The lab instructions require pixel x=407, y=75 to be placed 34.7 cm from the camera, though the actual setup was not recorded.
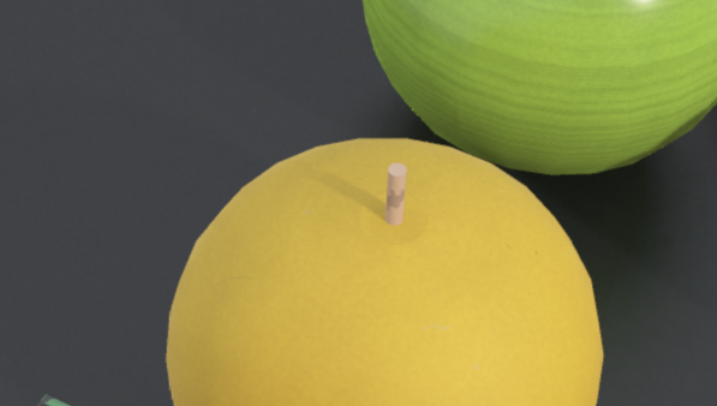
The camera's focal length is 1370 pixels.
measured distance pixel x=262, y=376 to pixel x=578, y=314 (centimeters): 4.7
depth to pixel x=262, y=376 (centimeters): 18.9
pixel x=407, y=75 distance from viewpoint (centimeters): 26
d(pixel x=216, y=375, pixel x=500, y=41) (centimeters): 8.4
